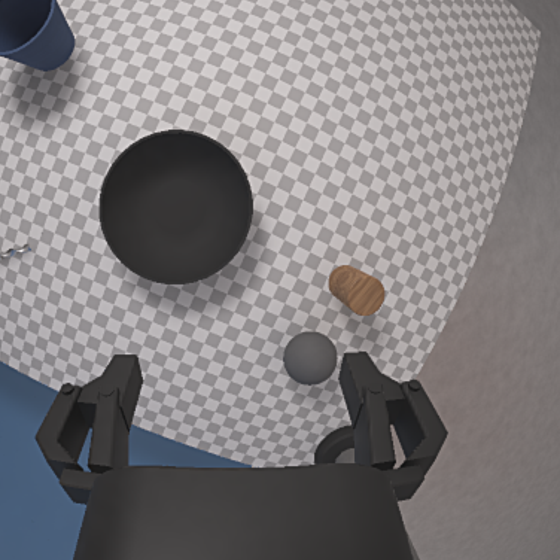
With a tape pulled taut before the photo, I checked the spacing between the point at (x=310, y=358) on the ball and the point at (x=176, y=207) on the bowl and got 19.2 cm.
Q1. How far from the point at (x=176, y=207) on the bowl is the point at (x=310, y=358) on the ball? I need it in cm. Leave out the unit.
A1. 19.2

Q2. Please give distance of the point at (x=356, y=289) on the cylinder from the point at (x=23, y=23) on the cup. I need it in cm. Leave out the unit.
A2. 42.6

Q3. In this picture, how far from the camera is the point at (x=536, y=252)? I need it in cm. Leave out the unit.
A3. 121.5

